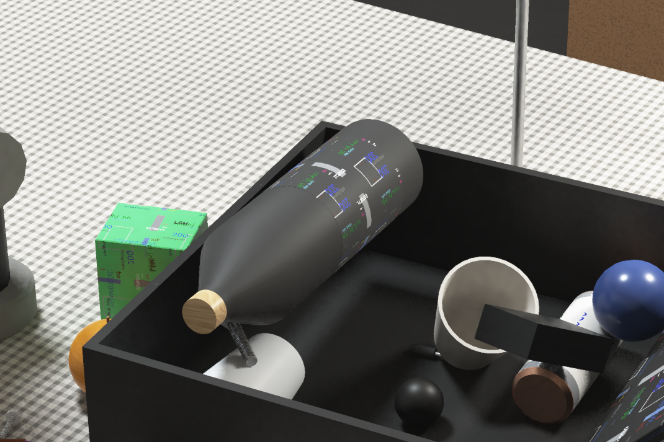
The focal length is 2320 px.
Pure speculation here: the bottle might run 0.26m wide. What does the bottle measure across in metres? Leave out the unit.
0.09
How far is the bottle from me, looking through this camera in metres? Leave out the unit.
1.83
